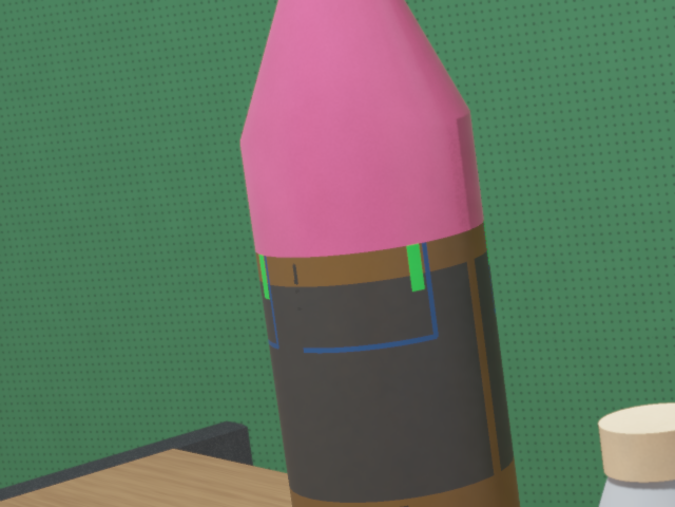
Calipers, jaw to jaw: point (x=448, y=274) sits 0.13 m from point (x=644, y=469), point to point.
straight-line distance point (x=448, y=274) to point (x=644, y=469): 0.13 m
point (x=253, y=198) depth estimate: 0.64 m
